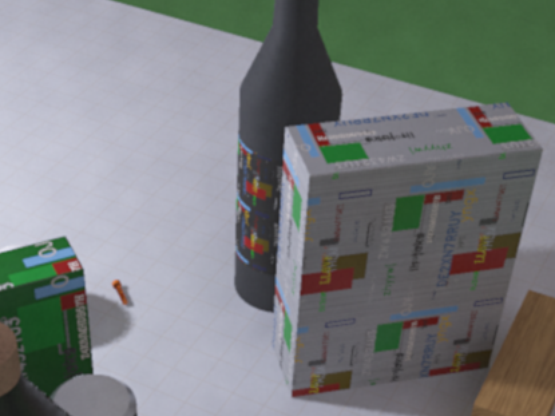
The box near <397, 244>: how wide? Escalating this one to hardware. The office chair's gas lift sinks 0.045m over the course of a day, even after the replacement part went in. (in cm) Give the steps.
Distance ~ 78.9 cm
Opposite edges: (277, 263), (520, 236)
Apparent size = sqrt((520 - 277)**2 + (263 - 236)**2) = 244 px
Focal length ~ 1110 px
Physical size = distance * apparent size / focal length = 78.9 * 244 / 1110 = 17.3 cm
